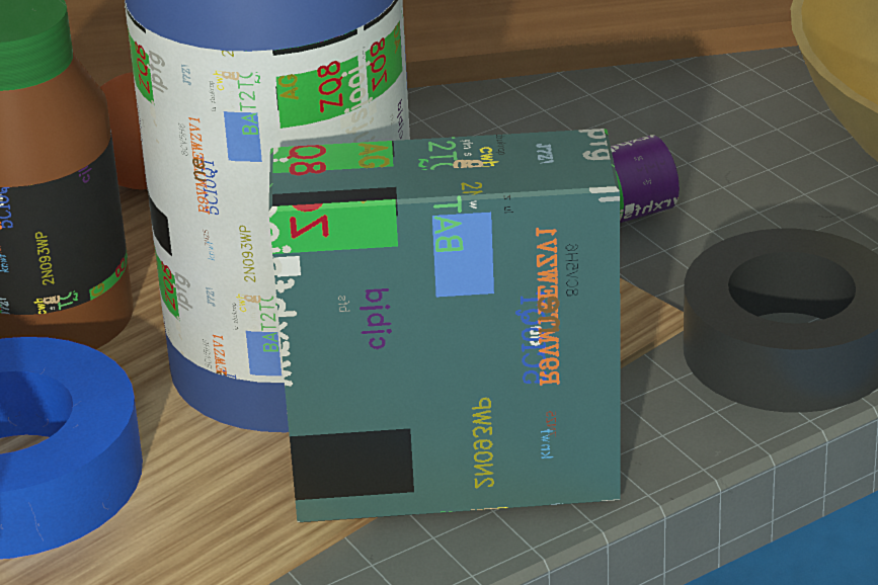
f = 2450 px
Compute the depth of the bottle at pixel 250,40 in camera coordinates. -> 534 millimetres
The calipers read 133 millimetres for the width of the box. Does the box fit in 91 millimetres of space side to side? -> no
